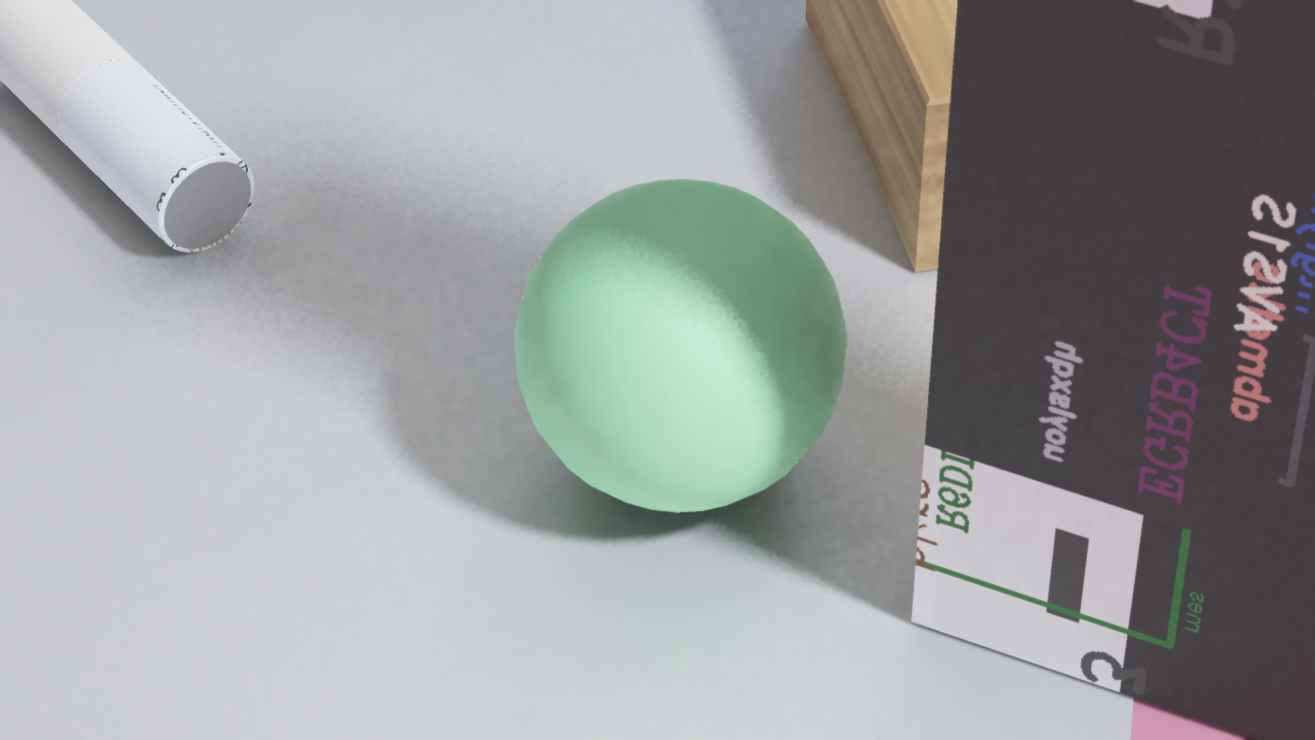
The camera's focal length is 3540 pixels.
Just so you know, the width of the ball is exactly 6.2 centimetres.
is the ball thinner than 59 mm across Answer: no
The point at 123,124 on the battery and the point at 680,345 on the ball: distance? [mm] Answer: 158 mm
